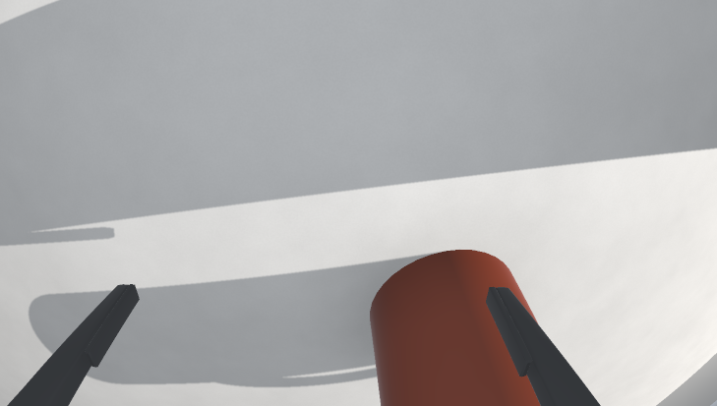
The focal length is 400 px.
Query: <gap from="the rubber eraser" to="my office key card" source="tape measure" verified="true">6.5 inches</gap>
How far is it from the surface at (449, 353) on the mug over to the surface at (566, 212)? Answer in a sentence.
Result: In the real scene, the surface at (449, 353) on the mug and the surface at (566, 212) are separated by 3.7 inches, point to point.
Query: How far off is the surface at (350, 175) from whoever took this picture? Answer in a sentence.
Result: Relative to the camera, the surface at (350, 175) sits at a depth of 6.2 inches.
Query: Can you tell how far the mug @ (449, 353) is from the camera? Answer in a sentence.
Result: The z-distance from the camera to the mug @ (449, 353) is 5.3 inches.
